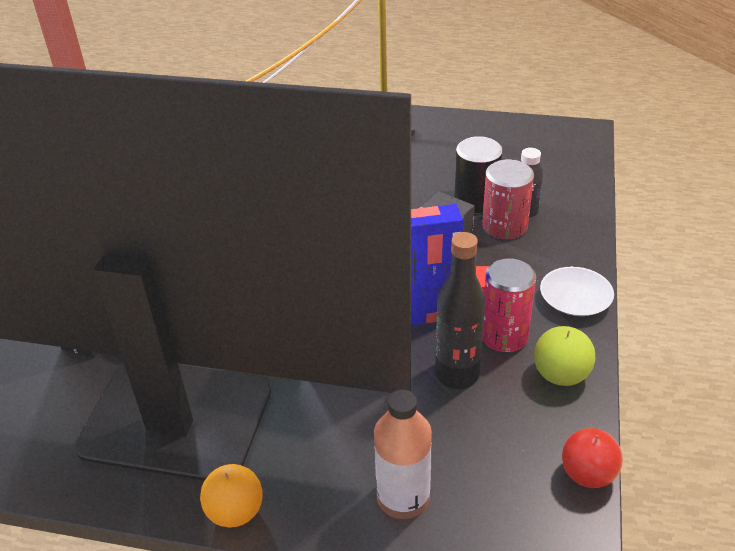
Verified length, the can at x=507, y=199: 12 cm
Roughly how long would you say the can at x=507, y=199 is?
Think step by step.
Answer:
True size = 12.0 cm (as stated)
Answer: 12.0 cm
